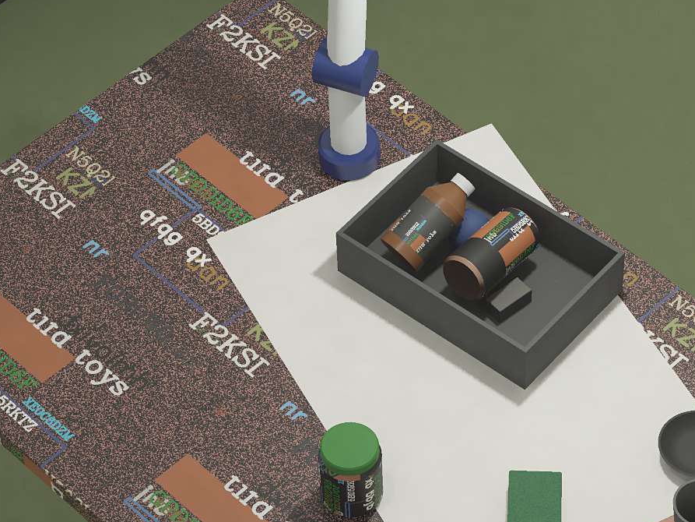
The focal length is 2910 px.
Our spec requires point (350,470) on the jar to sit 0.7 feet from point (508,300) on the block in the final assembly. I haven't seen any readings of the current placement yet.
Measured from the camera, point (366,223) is 12.1 feet away.
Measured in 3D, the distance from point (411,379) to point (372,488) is 0.7 feet.
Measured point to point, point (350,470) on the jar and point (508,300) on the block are 1.2 feet apart.
